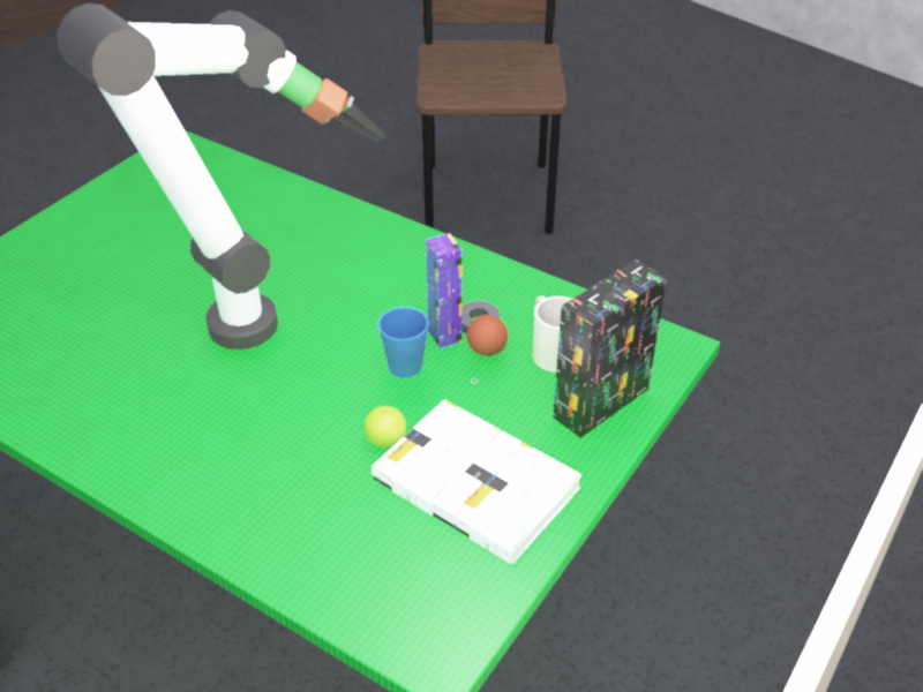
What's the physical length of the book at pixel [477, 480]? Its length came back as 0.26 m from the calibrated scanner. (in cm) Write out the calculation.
Real size = 26.0 cm (given)
So the length is 26.0 cm.
